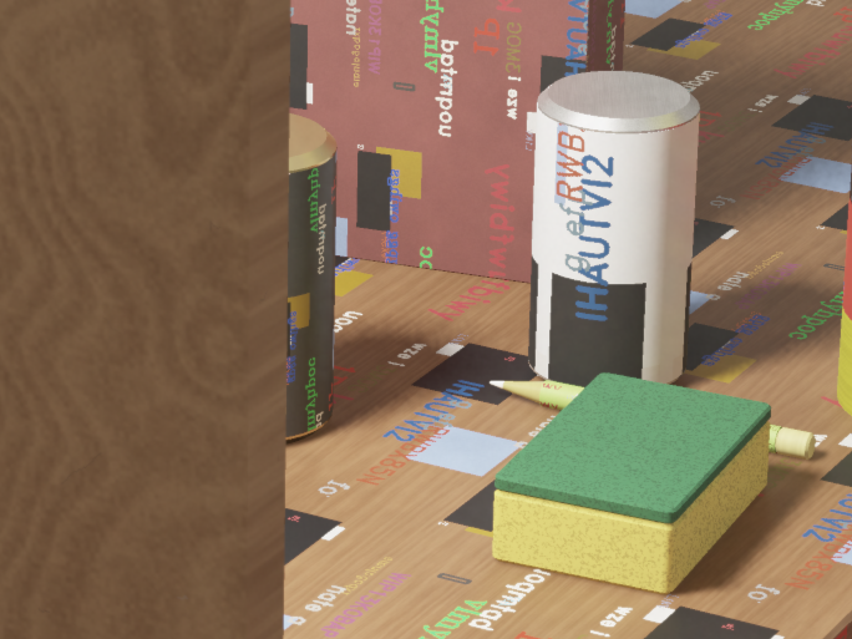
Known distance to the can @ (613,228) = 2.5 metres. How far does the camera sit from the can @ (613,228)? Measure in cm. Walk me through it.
Depth = 250.0 cm (as stated)
So the depth is 250.0 cm.
